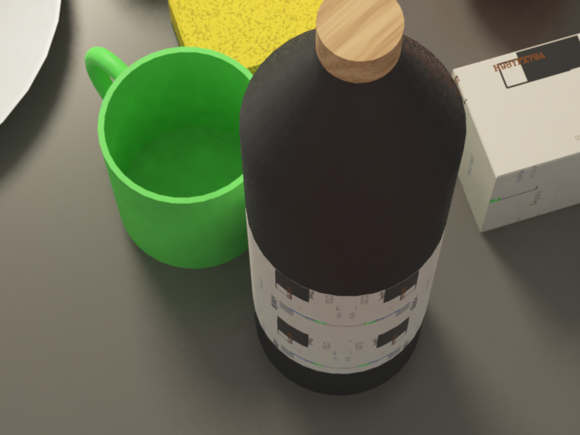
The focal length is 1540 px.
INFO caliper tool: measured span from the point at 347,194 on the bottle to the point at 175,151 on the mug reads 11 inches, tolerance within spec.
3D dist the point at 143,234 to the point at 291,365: 4 inches
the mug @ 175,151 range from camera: 32.2 inches
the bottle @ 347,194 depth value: 21.7 inches
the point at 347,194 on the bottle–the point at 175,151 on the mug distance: 11 inches
